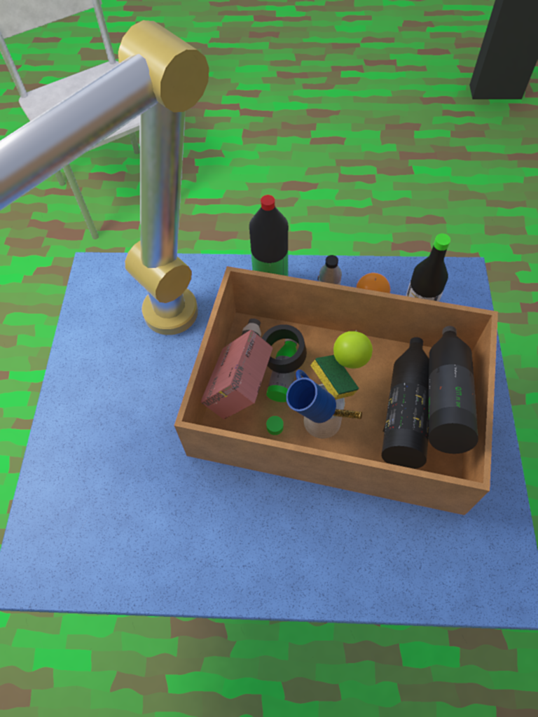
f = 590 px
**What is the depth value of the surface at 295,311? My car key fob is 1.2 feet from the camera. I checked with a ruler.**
It's 4.6 feet away.

